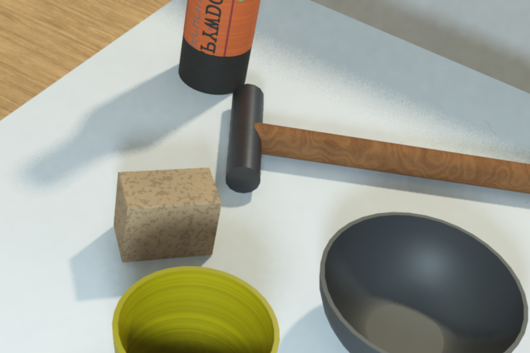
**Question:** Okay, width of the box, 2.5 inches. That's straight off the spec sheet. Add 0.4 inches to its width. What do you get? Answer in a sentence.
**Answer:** That comes to 2.9 inches.

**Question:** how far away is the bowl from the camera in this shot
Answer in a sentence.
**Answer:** That's 22.6 inches.

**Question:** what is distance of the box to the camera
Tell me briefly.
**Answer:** 21.1 inches.

